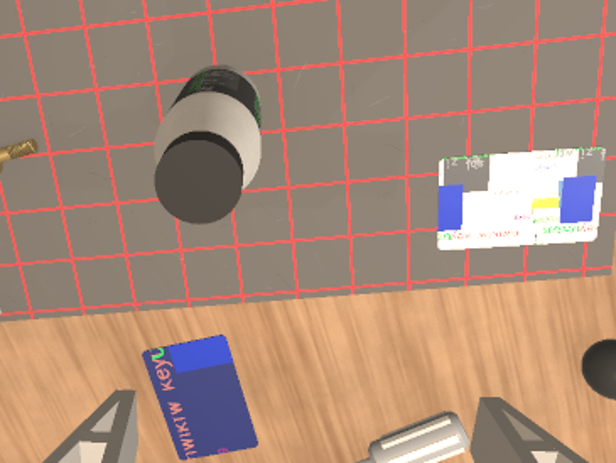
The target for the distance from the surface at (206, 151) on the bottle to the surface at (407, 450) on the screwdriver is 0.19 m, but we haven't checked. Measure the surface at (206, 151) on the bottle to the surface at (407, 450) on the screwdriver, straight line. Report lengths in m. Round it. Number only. 0.27
